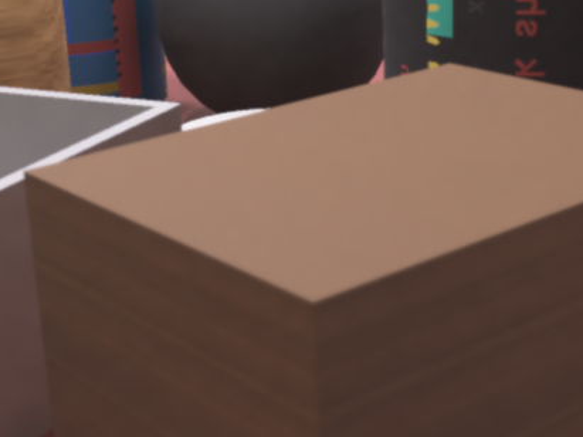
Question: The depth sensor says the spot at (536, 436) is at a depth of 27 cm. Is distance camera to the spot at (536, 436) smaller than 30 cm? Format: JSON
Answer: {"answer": true}

